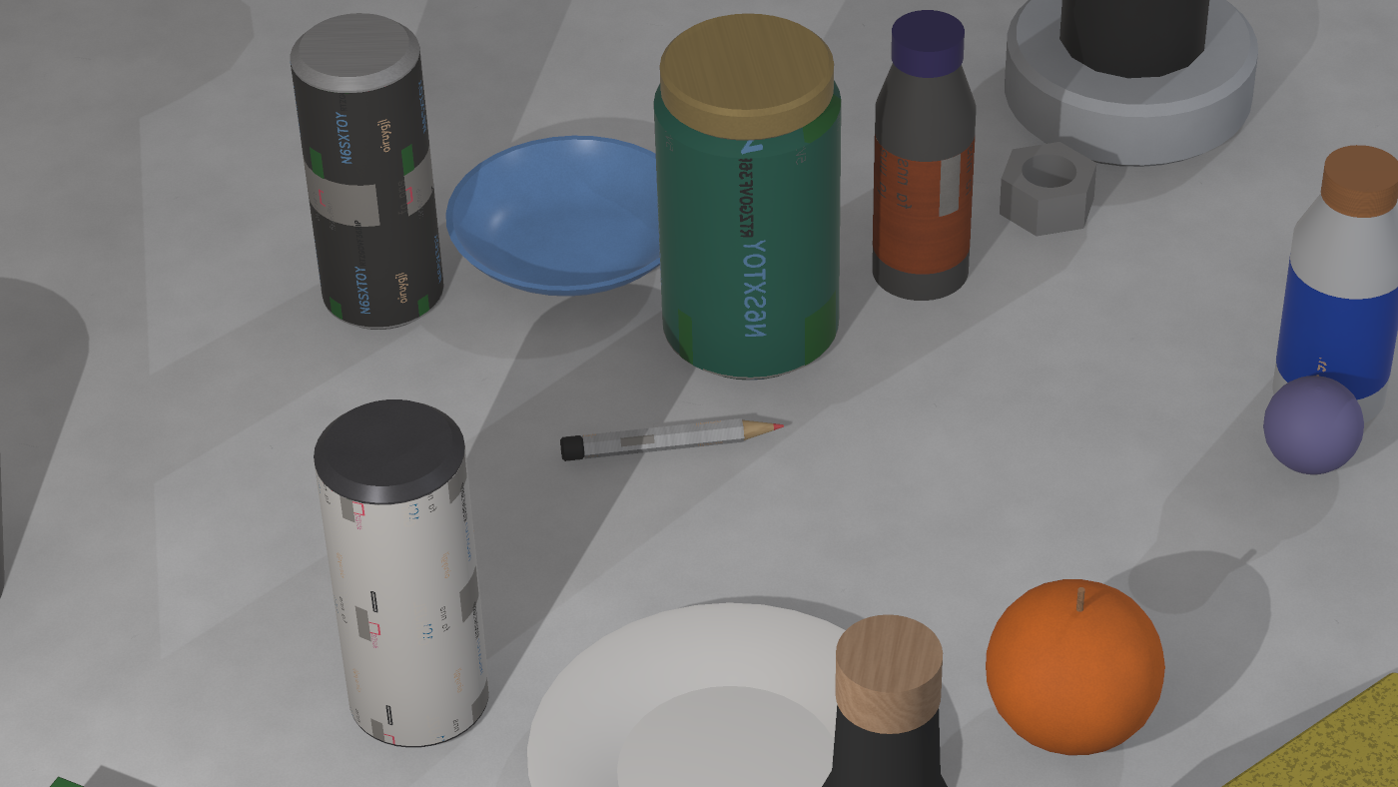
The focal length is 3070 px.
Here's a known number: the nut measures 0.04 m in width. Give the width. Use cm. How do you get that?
Real span ≈ 4.0 cm (from the question)
Answer: 4.0 cm
